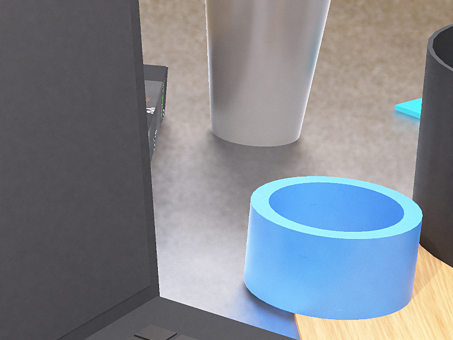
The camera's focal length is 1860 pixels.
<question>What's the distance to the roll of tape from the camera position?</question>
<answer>about 100.3 cm</answer>
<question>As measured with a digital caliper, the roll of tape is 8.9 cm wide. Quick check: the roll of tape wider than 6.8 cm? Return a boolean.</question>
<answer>true</answer>
